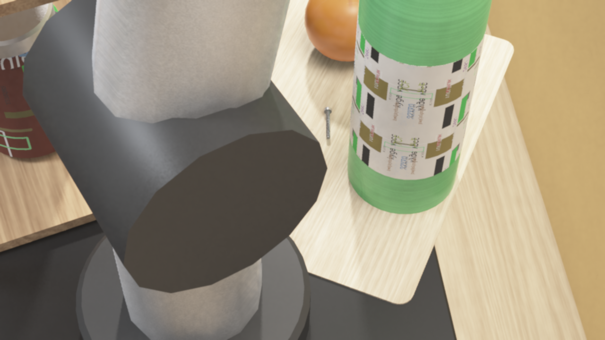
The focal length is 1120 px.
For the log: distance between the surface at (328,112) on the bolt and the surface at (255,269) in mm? approximately 201 mm
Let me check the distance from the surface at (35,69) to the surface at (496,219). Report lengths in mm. approximately 1186 mm
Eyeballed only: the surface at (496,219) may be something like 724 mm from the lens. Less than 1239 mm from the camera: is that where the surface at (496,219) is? nope
